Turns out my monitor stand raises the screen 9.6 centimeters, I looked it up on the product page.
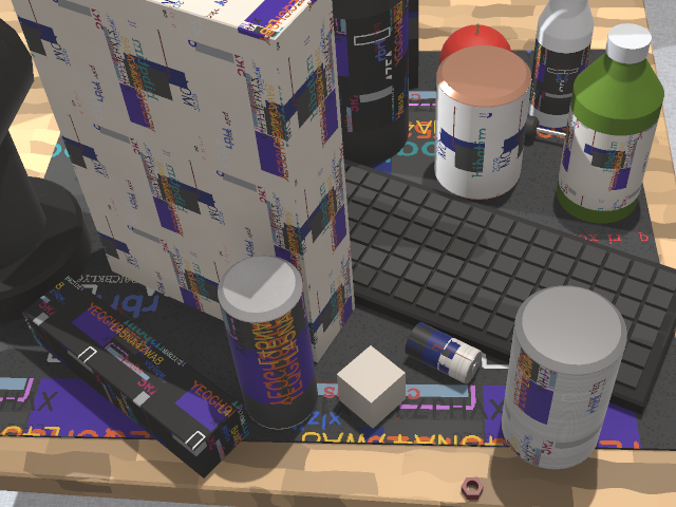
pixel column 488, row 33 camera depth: 85.9 centimeters
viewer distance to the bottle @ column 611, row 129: 70.7 centimeters
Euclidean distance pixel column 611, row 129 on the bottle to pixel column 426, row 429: 26 centimeters
